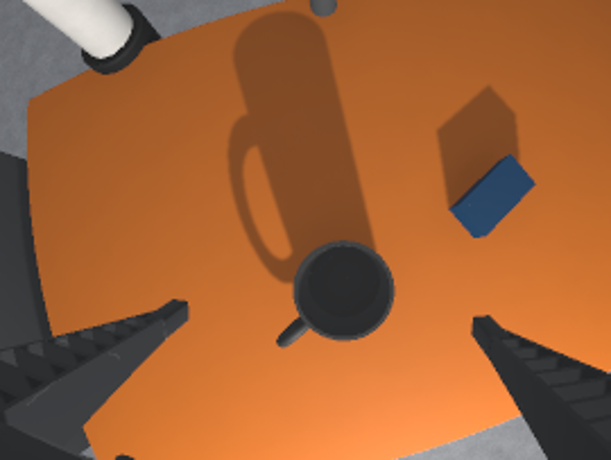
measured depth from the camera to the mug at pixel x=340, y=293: 35.2 cm
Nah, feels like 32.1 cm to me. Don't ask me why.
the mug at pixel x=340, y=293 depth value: 35.2 cm
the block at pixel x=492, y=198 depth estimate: 31.4 cm
